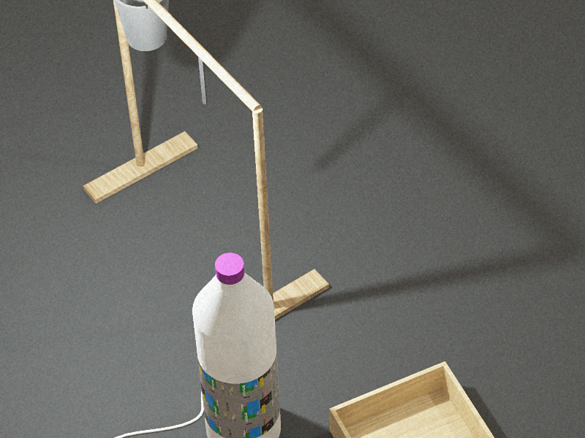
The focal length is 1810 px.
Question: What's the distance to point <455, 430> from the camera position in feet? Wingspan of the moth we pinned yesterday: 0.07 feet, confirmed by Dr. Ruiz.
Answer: 6.9 feet

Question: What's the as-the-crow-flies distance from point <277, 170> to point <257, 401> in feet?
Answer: 1.5 feet

